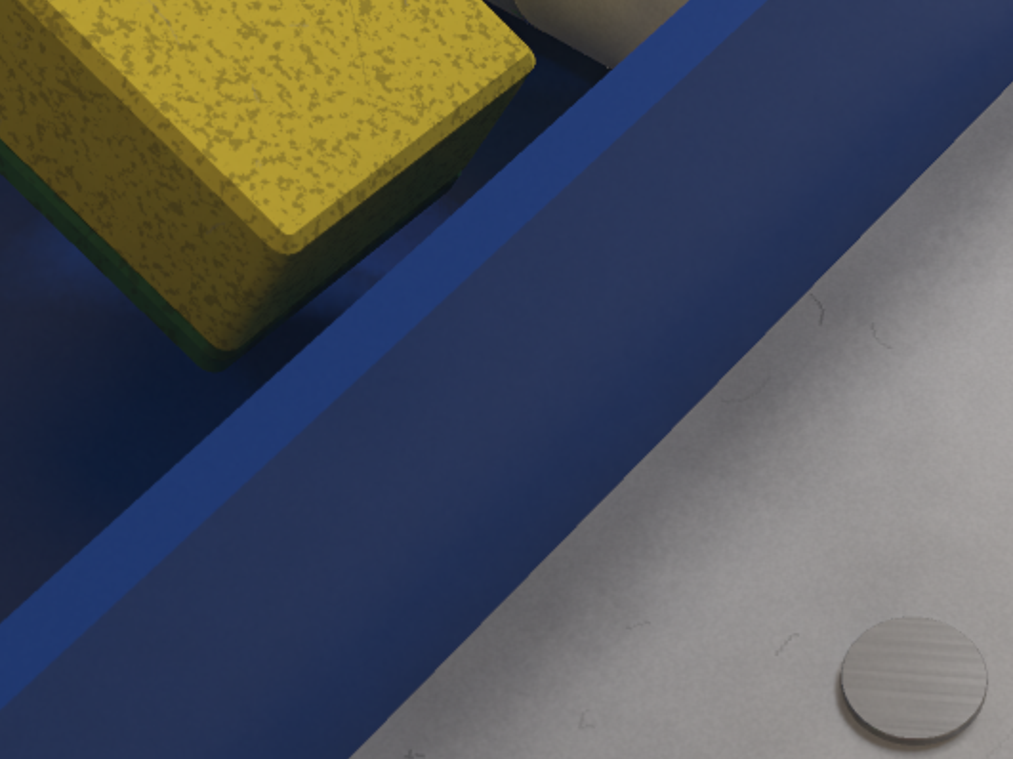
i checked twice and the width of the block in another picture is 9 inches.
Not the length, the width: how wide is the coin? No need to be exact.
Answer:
About 1 inch.
